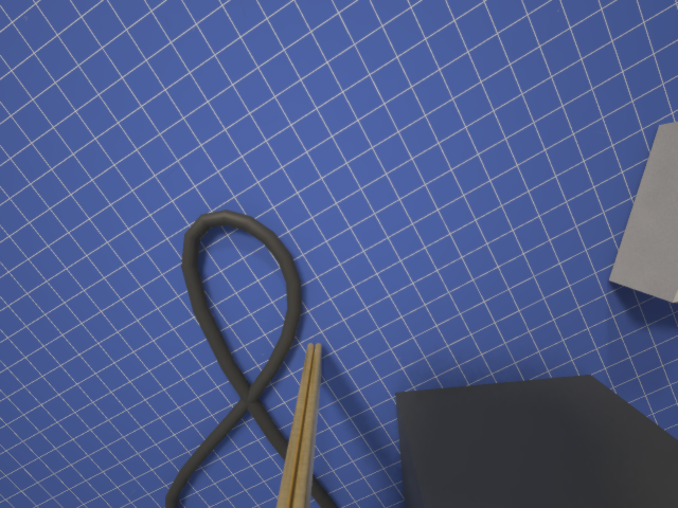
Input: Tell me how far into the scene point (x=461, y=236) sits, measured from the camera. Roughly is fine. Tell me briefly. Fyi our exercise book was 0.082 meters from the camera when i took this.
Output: Relative to the camera, point (x=461, y=236) sits at a depth of 0.13 meters.
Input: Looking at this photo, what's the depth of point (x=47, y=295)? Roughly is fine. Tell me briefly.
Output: Point (x=47, y=295) sits 0.14 meters from the camera.
